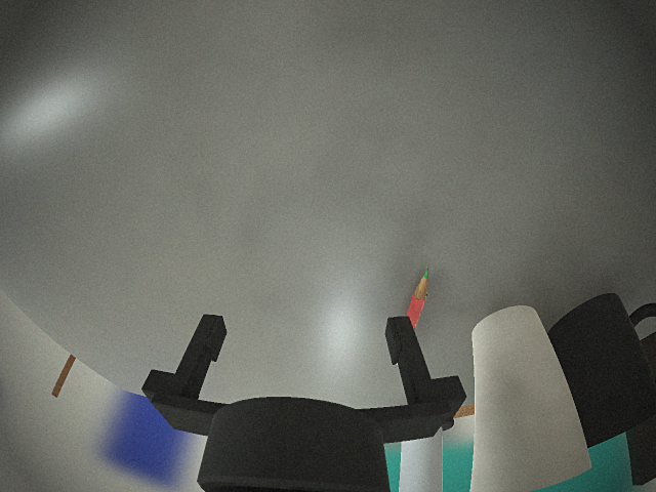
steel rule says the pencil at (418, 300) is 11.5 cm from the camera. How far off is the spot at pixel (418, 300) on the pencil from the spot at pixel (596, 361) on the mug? 11.7 cm.
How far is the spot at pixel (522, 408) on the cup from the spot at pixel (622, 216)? 9.8 cm.
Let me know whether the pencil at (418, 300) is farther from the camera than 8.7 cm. Yes.
